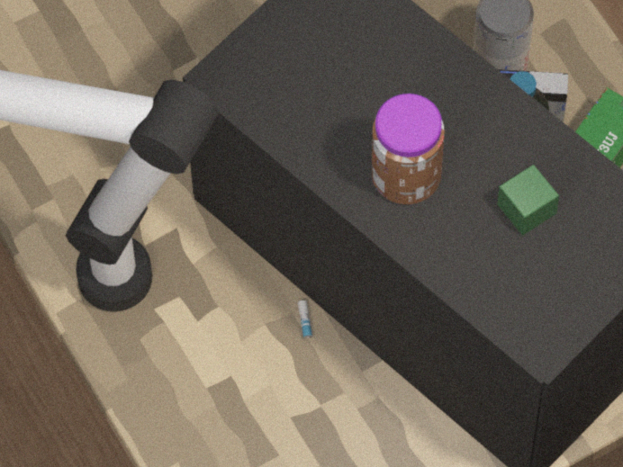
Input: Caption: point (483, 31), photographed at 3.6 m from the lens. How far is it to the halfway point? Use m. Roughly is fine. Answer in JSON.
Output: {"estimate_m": 1.8}
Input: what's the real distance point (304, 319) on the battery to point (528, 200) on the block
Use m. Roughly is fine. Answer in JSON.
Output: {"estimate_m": 0.4}
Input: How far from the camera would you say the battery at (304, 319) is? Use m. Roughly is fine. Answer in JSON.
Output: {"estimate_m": 3.6}
